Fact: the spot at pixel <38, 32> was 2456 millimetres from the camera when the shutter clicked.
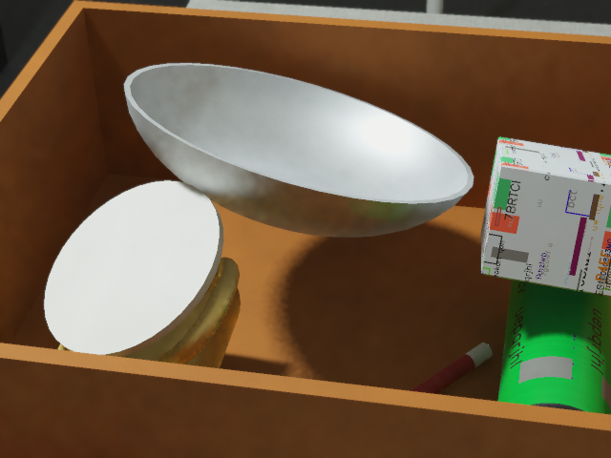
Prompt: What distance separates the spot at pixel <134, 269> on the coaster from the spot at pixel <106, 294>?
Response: 17 millimetres

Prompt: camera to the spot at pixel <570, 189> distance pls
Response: It's 575 millimetres away.

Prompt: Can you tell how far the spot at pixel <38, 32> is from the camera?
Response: I'll go with the given 2456 millimetres.

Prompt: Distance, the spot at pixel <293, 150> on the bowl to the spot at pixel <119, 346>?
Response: I get 191 millimetres.

